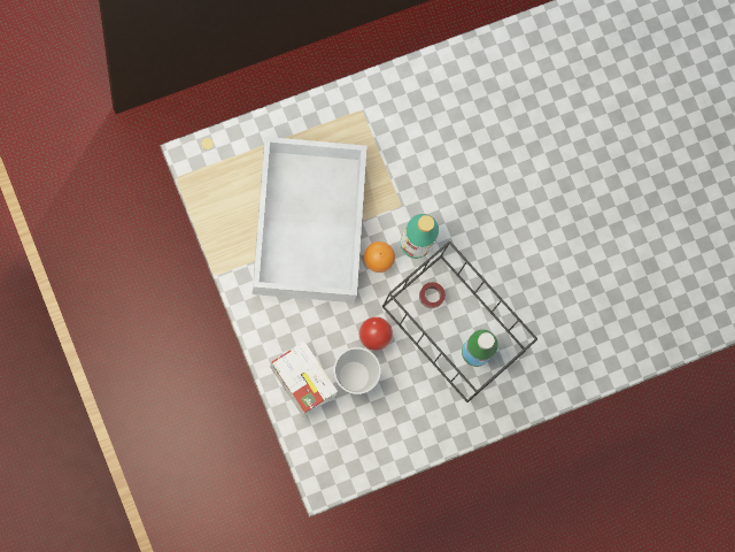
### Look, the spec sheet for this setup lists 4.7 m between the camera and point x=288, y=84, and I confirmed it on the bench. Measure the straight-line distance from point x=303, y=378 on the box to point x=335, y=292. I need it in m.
0.18 m

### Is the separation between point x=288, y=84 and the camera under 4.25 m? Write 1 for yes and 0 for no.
0

